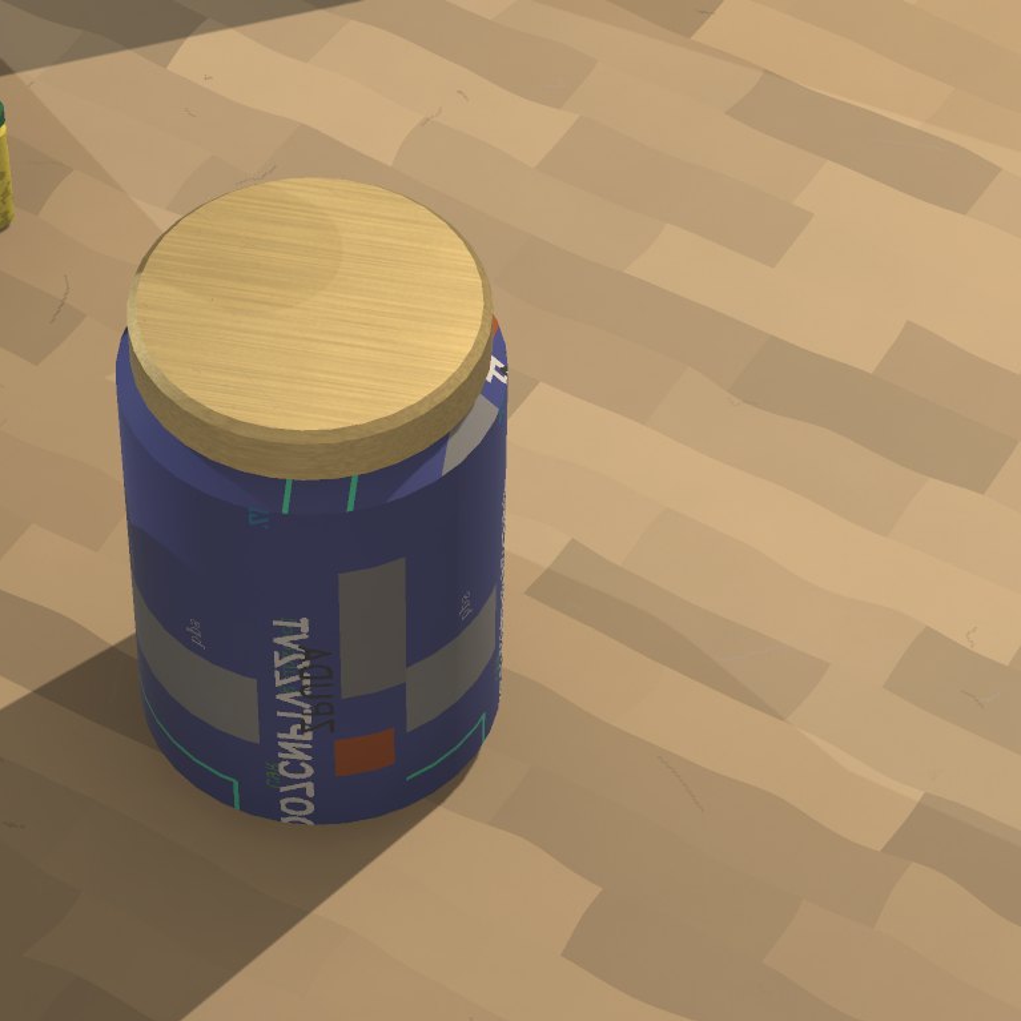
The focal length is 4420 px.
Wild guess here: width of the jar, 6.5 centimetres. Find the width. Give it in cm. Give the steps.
Depth ~ 93.6 cm
Edges: (125, 501), (505, 501)
Span in pixels = 505 - 125 = 380 px
Actual span = depth * span in pixels / focal length = 93.6 * 380 / 4420 = 8.0 cm
